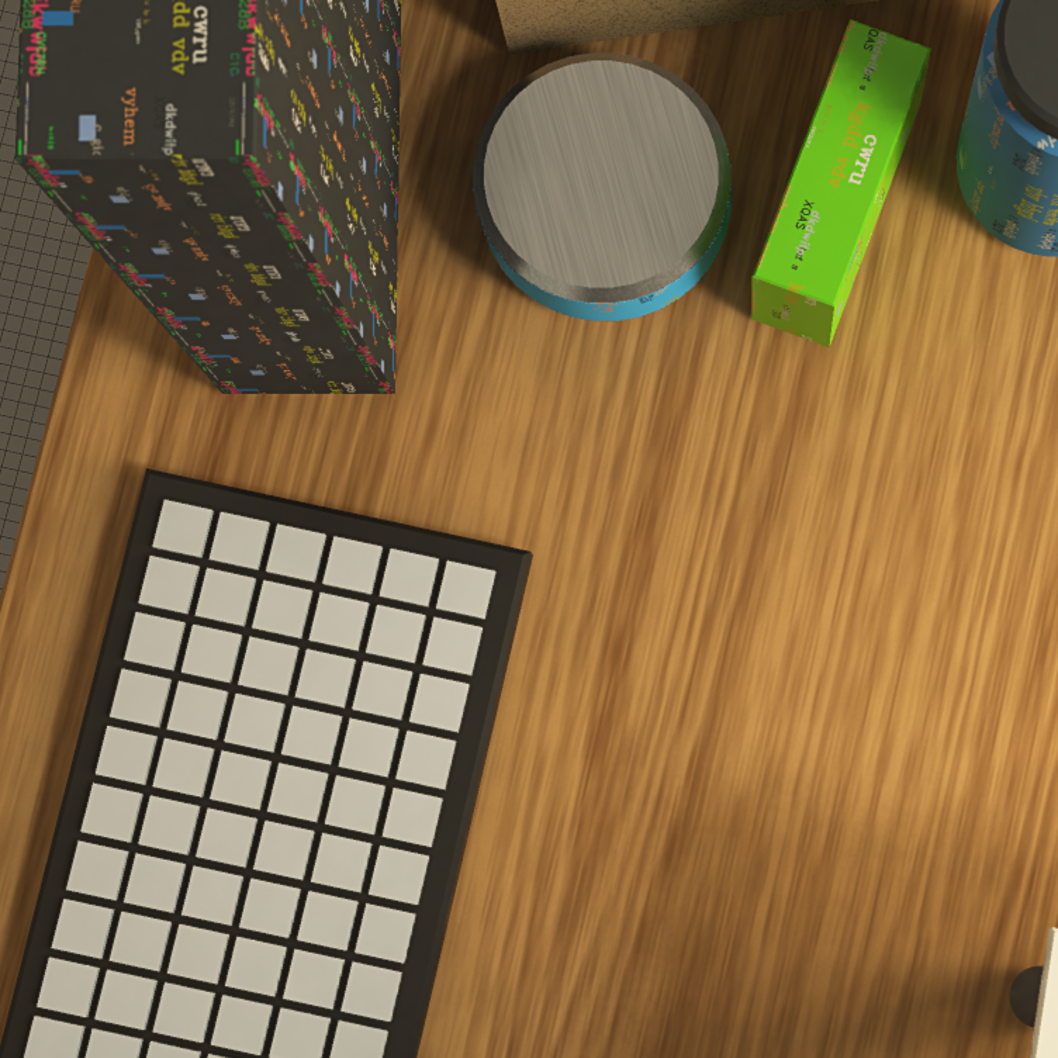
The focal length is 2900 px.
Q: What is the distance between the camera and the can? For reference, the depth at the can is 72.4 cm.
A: 72.4 cm
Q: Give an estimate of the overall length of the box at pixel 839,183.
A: approx. 7.8 cm
